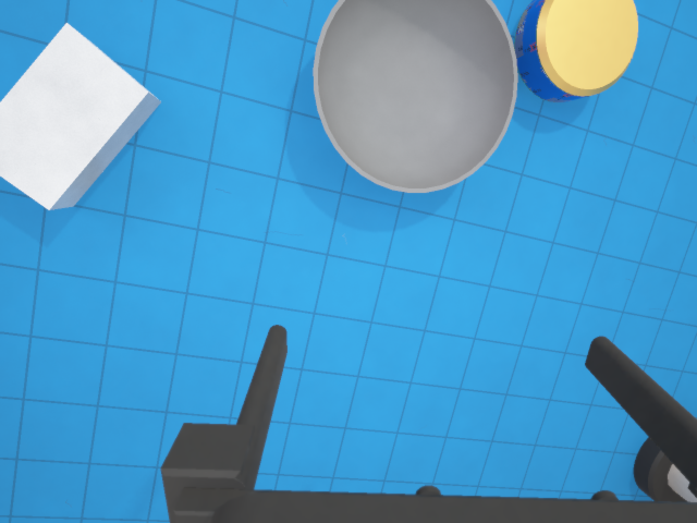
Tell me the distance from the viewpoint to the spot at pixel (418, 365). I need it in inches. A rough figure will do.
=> 14 in
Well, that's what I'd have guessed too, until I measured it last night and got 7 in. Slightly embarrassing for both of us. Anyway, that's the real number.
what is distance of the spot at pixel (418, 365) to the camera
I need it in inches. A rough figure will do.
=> 7 in
